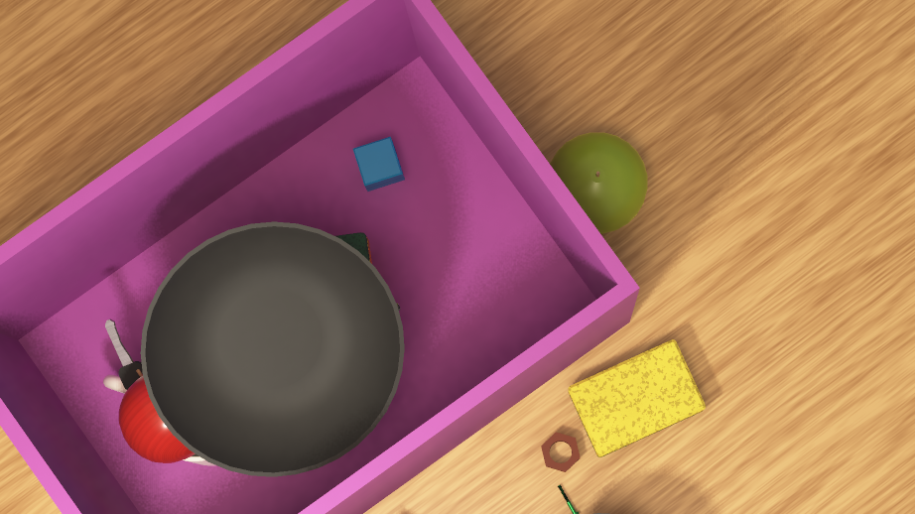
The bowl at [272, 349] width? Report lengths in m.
0.17 m

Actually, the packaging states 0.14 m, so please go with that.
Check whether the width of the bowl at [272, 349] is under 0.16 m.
yes

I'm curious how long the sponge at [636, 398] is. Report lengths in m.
0.07 m

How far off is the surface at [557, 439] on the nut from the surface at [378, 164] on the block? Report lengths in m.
0.19 m

